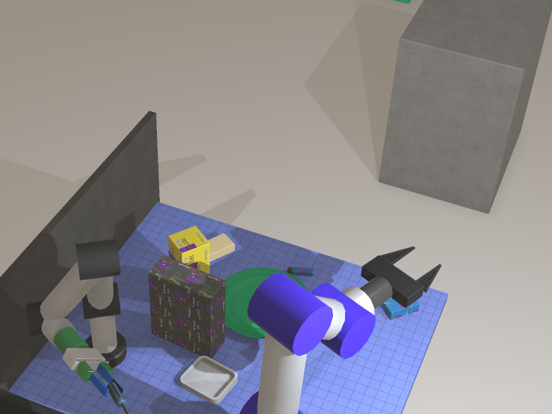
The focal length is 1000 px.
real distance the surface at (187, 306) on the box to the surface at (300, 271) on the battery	0.4 meters.
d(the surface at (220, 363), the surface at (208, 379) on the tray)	0.05 meters.
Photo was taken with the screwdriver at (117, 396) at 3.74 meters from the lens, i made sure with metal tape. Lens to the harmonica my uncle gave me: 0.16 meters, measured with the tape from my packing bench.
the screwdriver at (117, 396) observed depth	3.74 meters.
